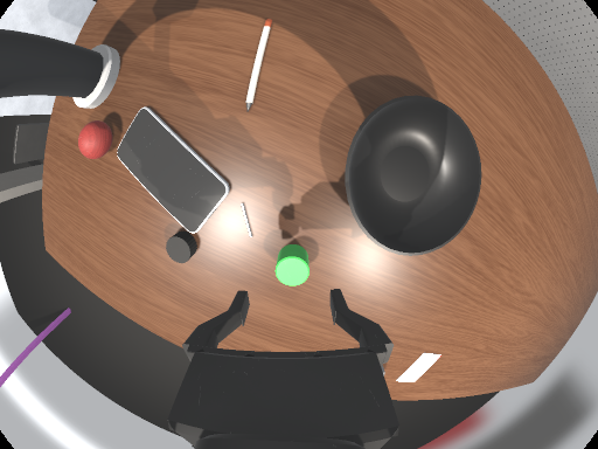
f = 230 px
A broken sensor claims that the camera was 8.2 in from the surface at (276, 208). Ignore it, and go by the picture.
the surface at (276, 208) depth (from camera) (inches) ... 9.1
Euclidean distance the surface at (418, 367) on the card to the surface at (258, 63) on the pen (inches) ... 20.3
